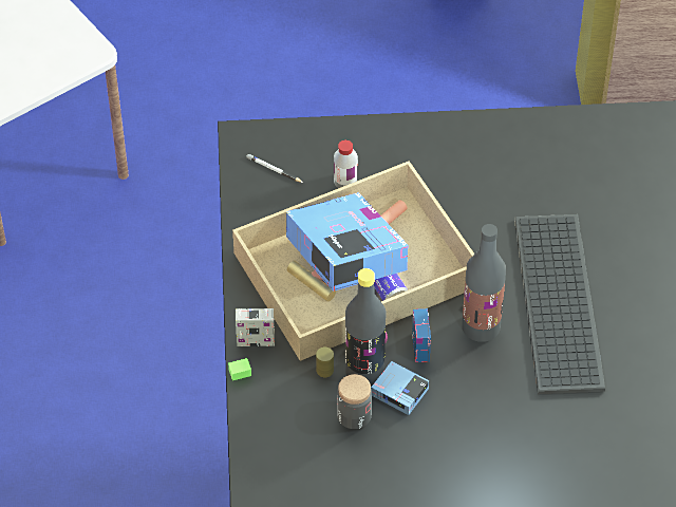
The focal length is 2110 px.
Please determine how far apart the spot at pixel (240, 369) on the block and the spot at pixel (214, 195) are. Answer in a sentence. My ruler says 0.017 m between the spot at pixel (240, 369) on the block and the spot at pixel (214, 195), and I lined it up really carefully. I think there's been a mix-up: it looks like 1.57 m, not 0.017 m.
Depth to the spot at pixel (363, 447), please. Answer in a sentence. It's 3.99 m away.
